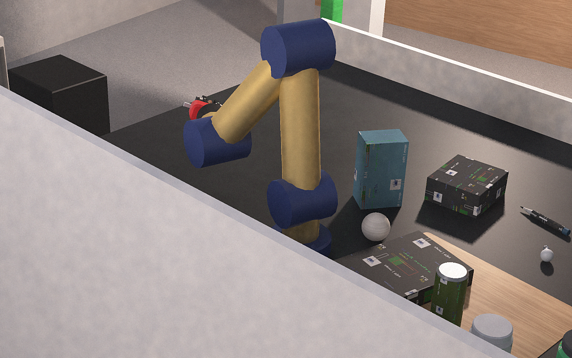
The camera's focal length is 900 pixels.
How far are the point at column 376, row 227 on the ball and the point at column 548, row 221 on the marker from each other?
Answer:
1.2 feet
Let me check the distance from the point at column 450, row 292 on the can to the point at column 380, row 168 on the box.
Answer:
1.5 feet
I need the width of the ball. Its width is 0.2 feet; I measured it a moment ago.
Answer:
0.2 feet
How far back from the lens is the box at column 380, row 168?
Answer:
6.6 feet
